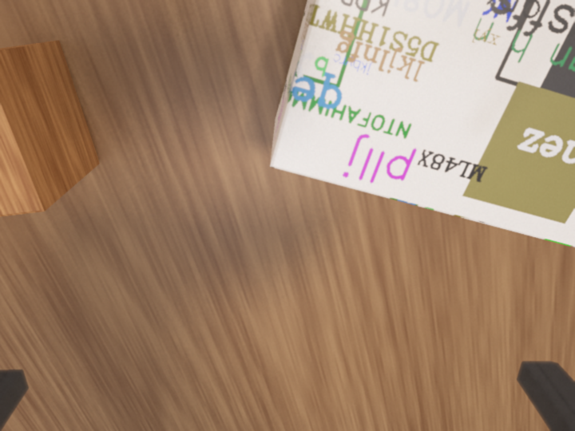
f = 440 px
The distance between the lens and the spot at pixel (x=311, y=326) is 24.4 cm.
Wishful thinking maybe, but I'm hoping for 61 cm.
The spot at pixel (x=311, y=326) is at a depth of 24.4 cm.
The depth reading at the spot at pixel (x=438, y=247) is 22.2 cm.
